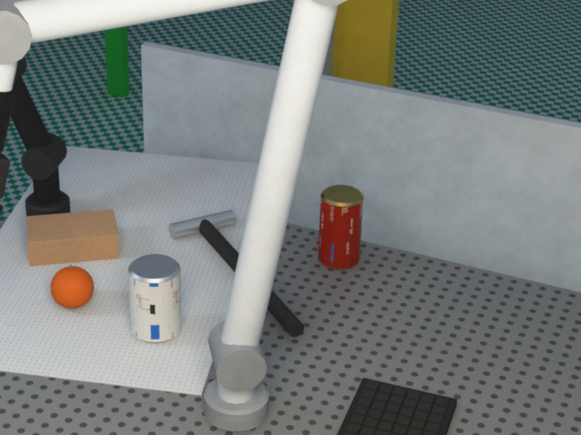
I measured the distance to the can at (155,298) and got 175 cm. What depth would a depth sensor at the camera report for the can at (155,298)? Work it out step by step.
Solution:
Depth = 175.0 cm (as stated)
No estimate is needed, so the answer is 175.0 cm.
